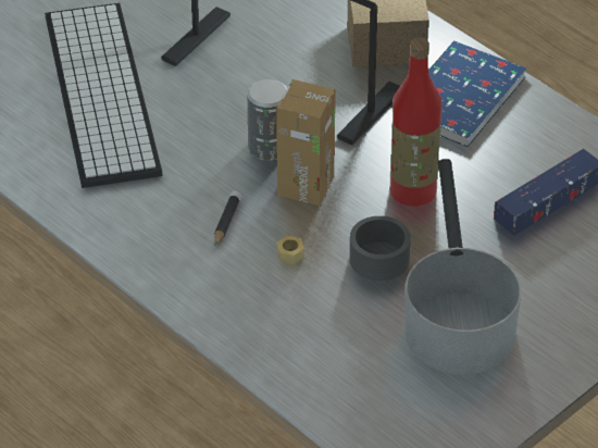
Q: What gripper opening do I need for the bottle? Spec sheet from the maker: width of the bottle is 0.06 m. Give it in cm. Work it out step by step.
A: Actual size = 6.0 cm (given)
No estimate is needed, so the answer is 6.0 cm.
